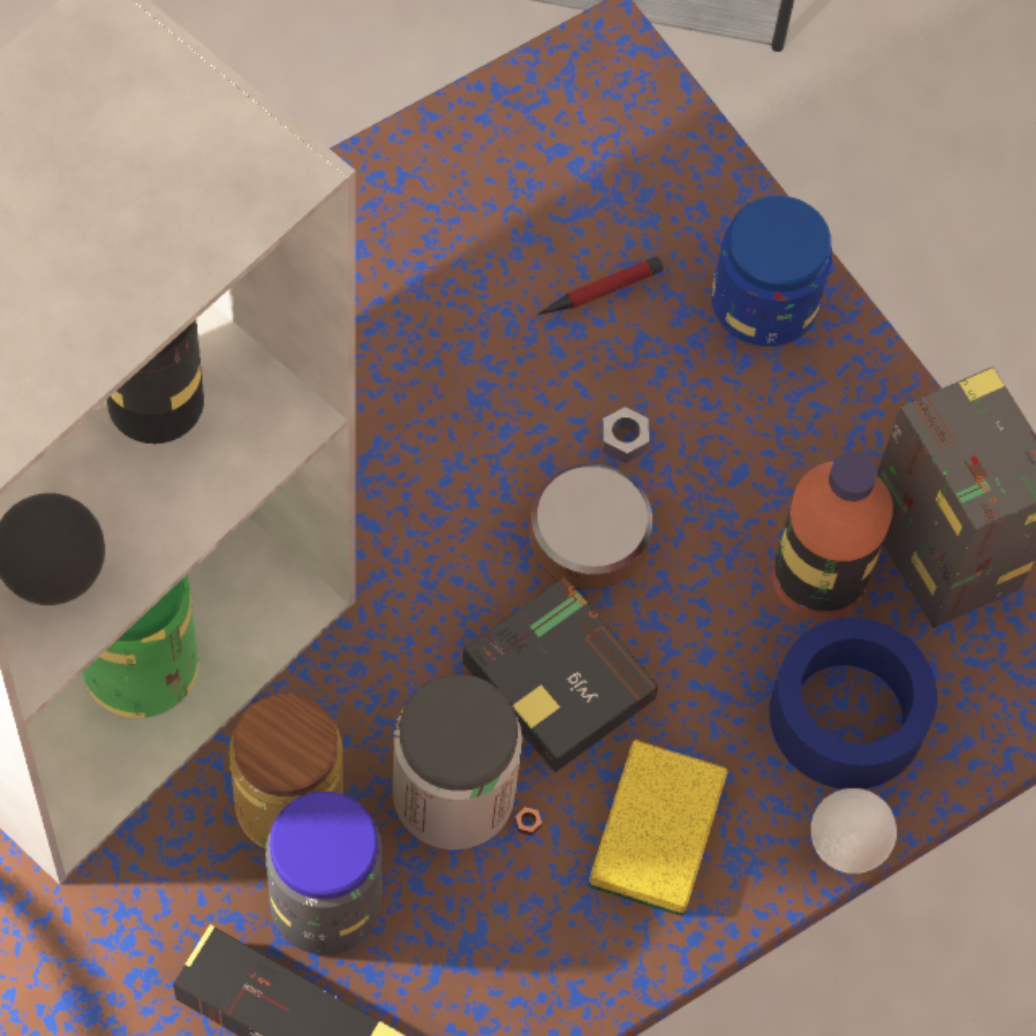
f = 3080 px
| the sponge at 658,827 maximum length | 0.11 metres. |
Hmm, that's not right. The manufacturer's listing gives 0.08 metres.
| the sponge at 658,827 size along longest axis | 0.08 metres. |
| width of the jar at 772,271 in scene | 0.06 metres. |
